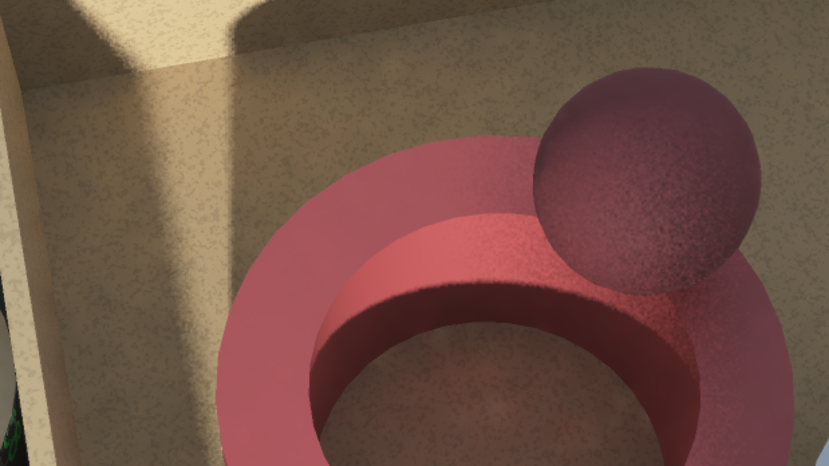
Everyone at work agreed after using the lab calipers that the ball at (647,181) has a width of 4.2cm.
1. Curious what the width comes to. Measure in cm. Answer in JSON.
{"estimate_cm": 4.2}
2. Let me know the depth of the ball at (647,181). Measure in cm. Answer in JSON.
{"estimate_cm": 37.2}
